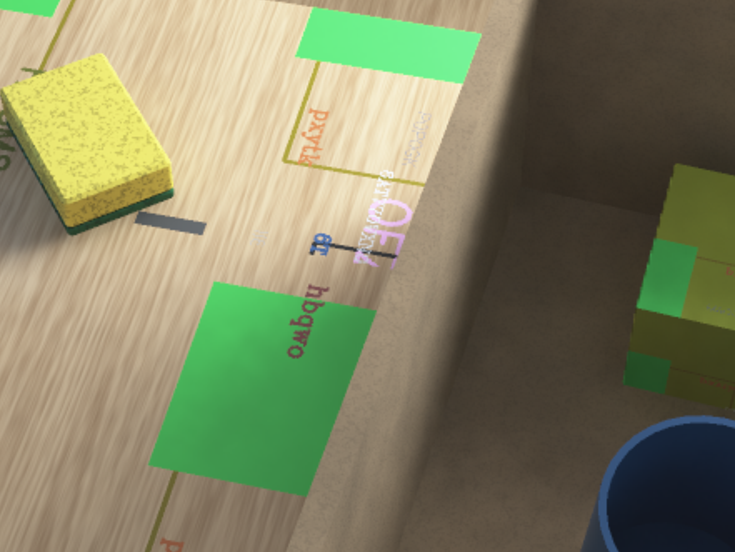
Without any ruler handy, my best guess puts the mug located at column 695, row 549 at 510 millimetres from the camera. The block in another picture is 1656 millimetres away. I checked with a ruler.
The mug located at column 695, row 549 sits 769 millimetres from the camera.
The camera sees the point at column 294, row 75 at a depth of 1061 millimetres.
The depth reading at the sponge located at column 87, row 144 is 991 millimetres.
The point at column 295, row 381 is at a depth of 928 millimetres.
